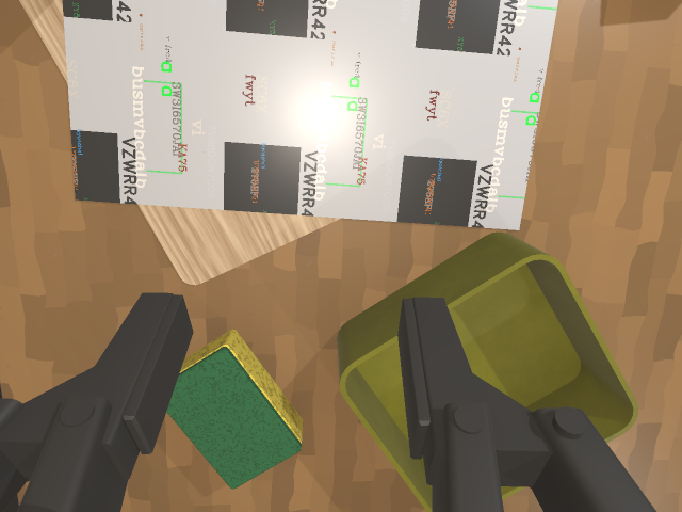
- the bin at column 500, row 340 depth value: 338 millimetres
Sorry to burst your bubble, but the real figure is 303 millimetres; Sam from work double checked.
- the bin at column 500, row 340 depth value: 303 millimetres
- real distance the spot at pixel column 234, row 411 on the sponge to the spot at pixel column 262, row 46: 210 millimetres
